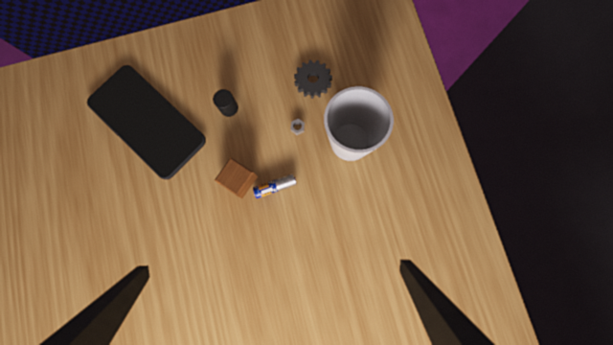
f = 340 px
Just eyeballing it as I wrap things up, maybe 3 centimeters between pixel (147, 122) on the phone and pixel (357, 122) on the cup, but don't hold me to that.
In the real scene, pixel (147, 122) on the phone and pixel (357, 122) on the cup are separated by 26 centimeters, point to point.
